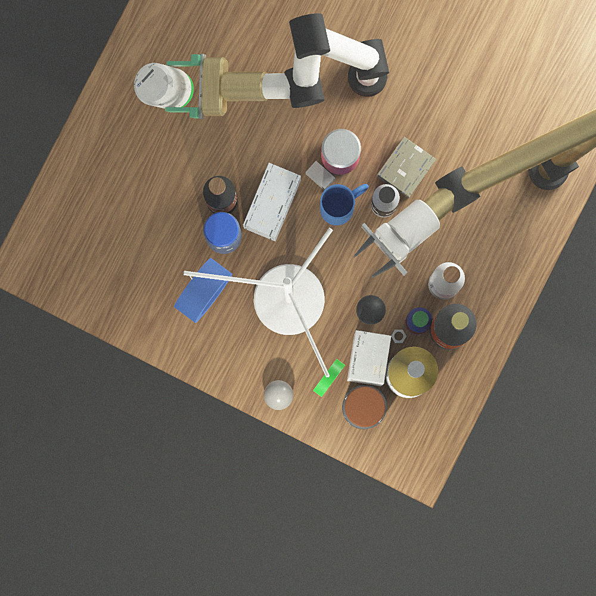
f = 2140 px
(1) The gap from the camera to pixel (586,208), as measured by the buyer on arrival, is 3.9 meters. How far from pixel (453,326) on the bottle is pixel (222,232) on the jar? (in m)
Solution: The distance from pixel (222,232) on the jar to pixel (453,326) on the bottle is 0.38 meters.
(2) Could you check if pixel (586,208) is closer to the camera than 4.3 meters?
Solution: Yes.
